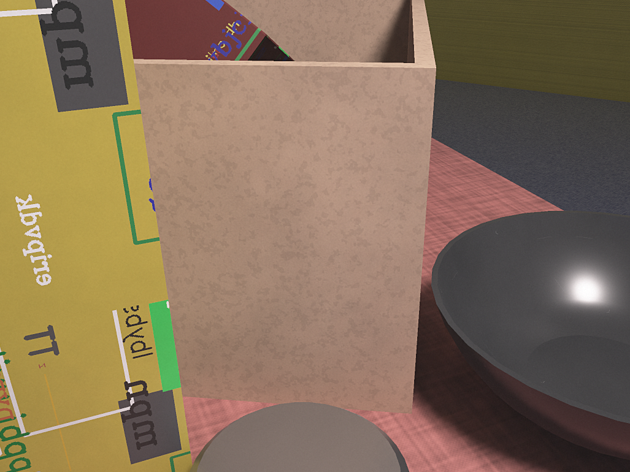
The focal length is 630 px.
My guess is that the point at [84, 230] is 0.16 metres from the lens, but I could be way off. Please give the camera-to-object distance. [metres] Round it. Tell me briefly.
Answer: That's 0.2 metres.
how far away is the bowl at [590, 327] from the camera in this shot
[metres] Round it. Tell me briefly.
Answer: About 0.37 metres.
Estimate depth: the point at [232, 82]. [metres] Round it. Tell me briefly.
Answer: Close to 0.25 metres.
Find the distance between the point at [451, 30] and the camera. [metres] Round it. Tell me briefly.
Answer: Around 3.4 metres.
